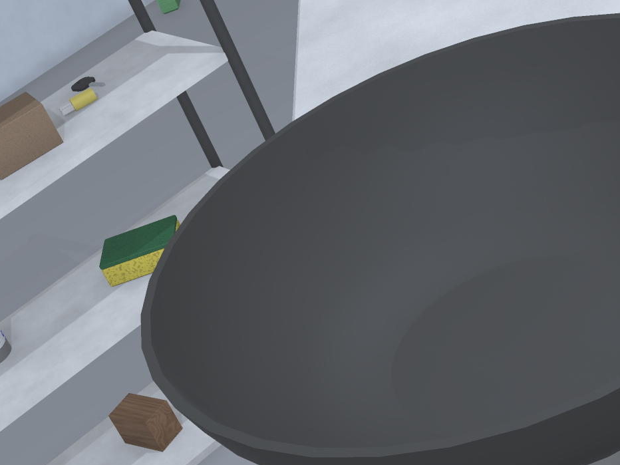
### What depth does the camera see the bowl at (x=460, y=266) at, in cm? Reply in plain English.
The bowl at (x=460, y=266) is at a depth of 44 centimetres.

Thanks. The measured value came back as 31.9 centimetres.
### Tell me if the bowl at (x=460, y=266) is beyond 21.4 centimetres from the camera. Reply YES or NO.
YES

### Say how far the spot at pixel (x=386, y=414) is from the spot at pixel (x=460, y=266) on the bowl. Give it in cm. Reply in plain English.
A string stretched from the spot at pixel (x=460, y=266) on the bowl to the spot at pixel (x=386, y=414) would measure 4.9 centimetres.

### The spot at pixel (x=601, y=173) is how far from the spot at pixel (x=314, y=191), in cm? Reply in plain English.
The segment joining the spot at pixel (x=314, y=191) and the spot at pixel (x=601, y=173) has a length of 6.7 centimetres.

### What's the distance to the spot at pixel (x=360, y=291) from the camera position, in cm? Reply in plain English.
Measured from the camera, the spot at pixel (x=360, y=291) is 31.9 centimetres away.

